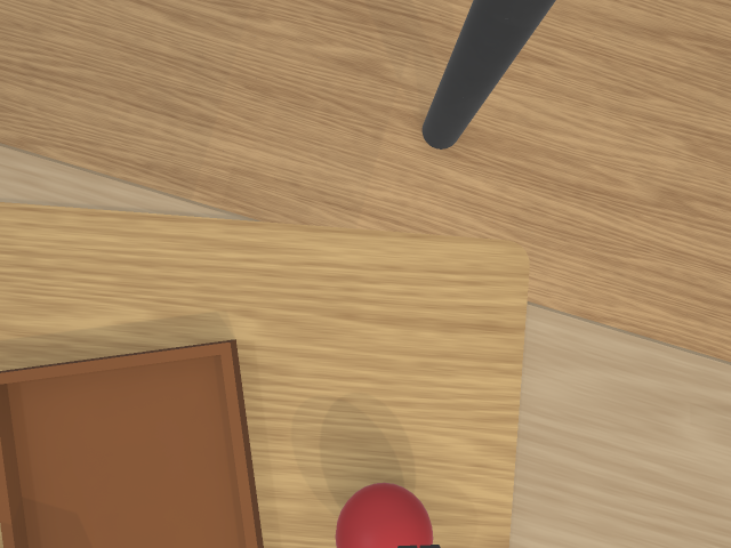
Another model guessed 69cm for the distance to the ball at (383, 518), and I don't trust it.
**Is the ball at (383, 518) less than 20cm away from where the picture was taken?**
No.

